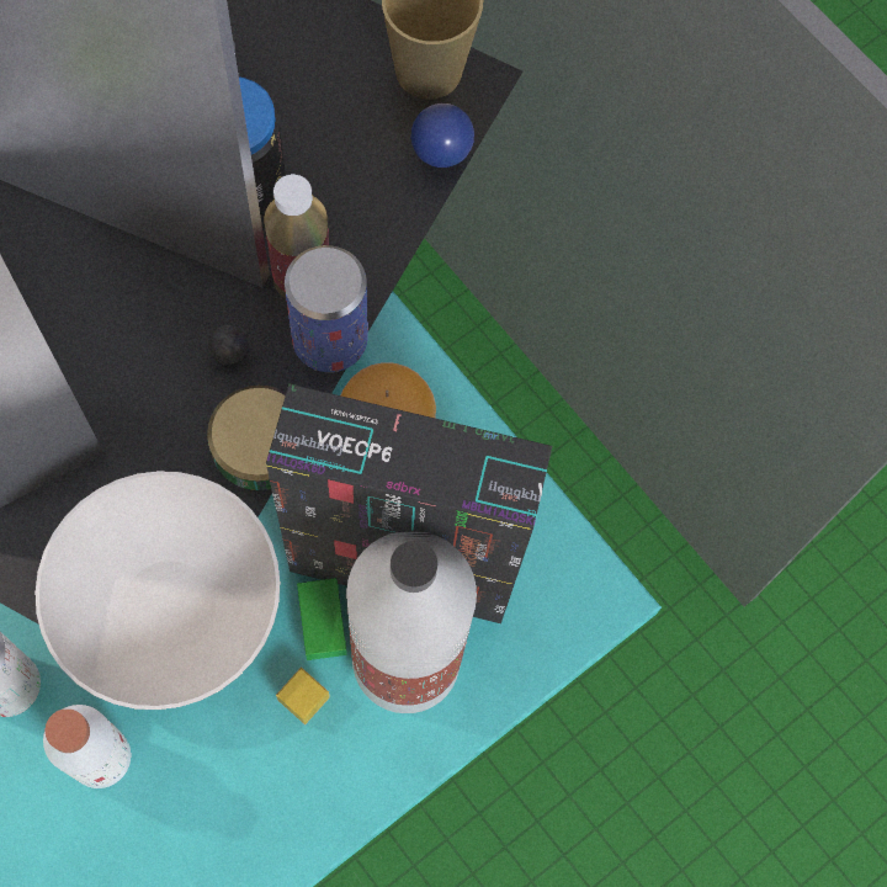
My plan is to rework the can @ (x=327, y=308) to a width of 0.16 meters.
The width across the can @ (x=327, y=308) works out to 0.06 meters.
